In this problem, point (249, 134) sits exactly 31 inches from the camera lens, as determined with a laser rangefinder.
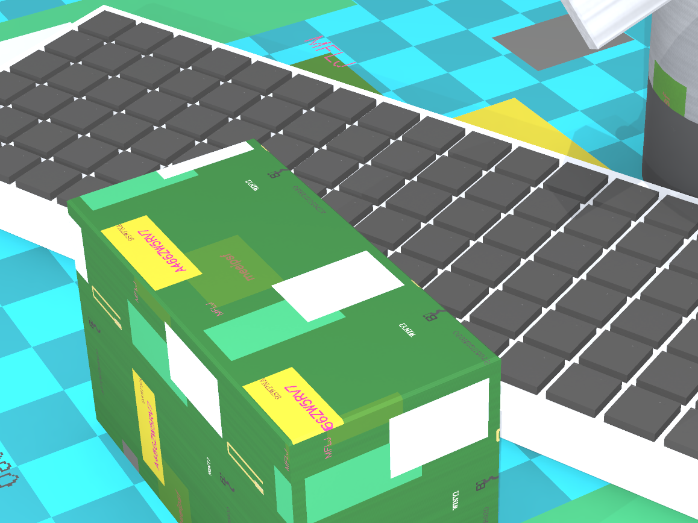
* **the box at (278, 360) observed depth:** 21 inches
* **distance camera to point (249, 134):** 31 inches
